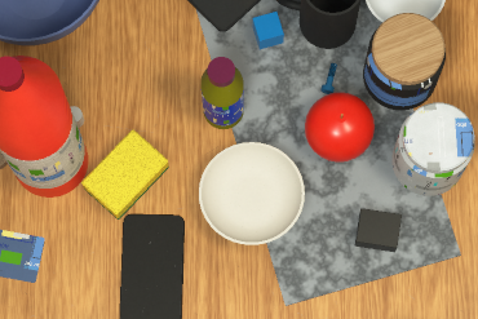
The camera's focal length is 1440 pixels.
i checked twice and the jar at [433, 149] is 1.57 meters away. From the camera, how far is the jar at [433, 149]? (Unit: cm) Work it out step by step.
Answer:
Depth ≈ 157.0 cm (as stated)
So the depth is 157.0 cm.
